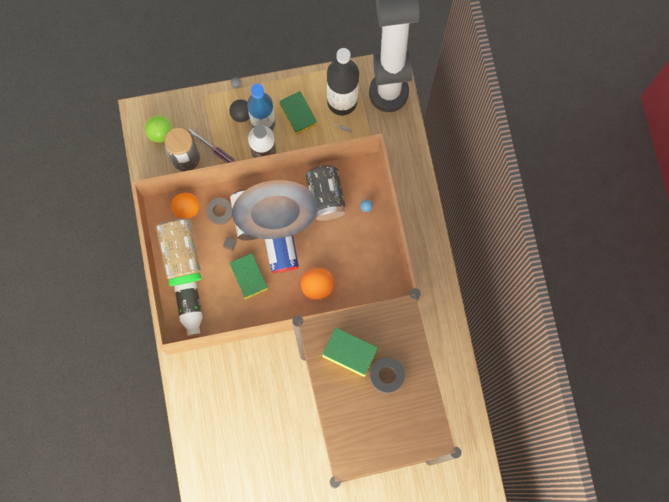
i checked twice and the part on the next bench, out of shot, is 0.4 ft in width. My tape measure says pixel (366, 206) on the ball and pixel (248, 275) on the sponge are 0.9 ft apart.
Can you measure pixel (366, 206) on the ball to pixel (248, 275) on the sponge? 0.9 ft
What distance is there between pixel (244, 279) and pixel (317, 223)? around 0.6 ft
